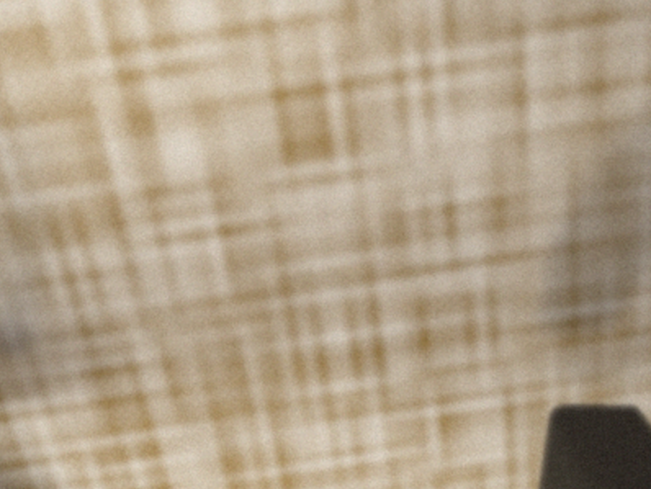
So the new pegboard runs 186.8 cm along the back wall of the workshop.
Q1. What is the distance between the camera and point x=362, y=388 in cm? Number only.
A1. 9.8

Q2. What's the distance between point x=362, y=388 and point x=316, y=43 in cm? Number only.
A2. 4.7

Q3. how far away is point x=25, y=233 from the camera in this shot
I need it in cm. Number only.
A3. 8.6

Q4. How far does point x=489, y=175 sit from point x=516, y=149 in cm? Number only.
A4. 0.4

